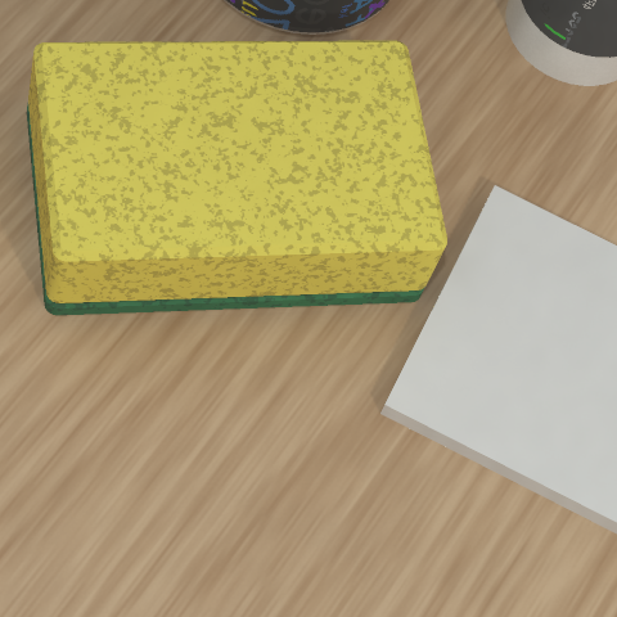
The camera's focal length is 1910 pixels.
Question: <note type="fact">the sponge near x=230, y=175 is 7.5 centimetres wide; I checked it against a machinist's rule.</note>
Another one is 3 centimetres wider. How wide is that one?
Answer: It works out to 10.5 centimetres.

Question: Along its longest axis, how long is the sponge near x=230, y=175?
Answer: It's 11 centimetres long.

